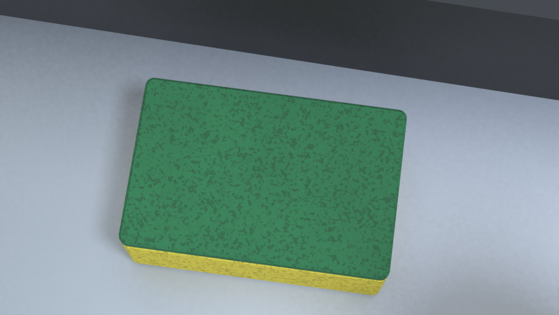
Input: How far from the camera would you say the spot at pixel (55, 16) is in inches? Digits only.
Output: 17.8
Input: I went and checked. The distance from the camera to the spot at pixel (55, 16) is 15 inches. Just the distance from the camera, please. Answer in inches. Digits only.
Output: 15
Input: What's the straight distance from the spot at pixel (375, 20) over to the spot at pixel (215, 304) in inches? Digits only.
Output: 4
